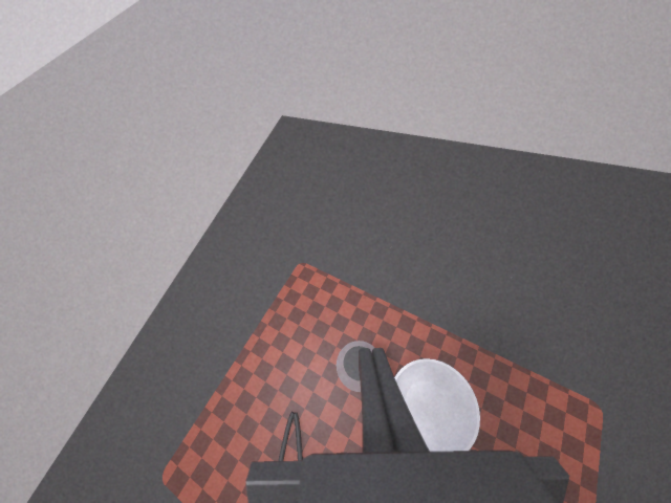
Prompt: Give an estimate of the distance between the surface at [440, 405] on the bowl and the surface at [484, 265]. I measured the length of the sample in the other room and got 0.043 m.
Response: Approx. 0.215 m.

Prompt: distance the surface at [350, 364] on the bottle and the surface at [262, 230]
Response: Approx. 0.311 m.

